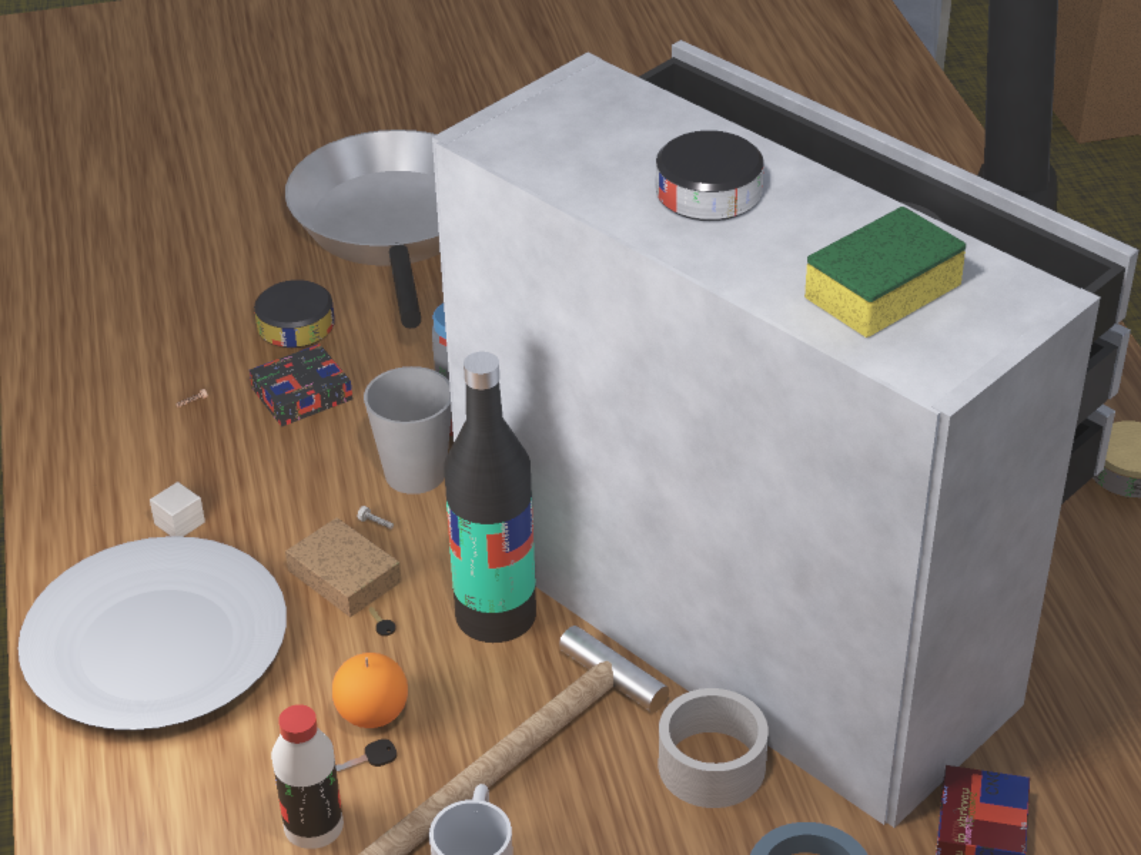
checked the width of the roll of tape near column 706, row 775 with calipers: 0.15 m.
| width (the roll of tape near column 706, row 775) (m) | 0.15 |
